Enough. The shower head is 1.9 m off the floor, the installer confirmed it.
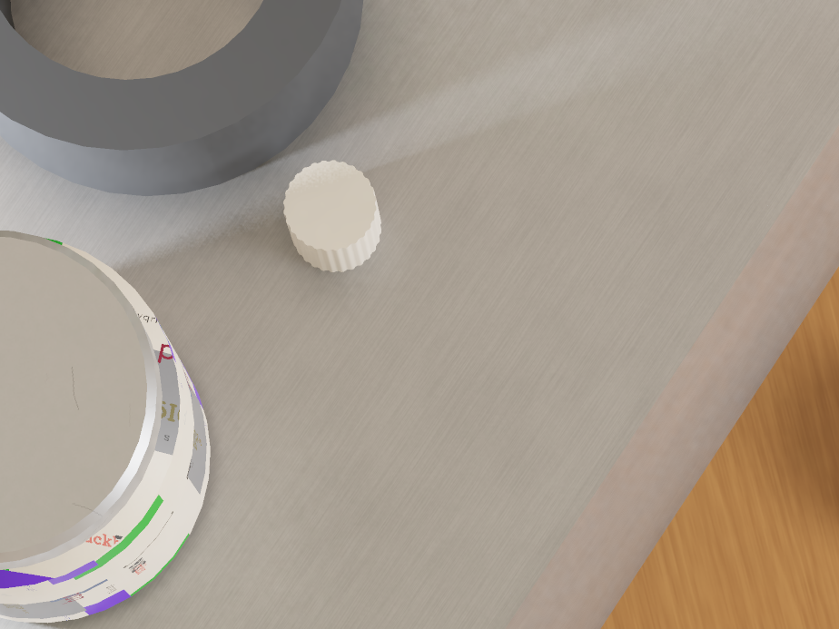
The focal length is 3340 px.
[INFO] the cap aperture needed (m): 0.023
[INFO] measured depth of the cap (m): 0.851
